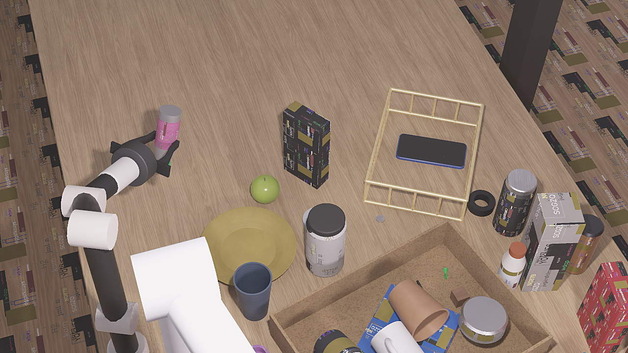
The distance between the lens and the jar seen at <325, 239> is 159 cm.
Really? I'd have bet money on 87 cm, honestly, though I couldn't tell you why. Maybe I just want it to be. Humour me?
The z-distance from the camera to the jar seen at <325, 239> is 159 cm.
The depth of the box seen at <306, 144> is 174 cm.
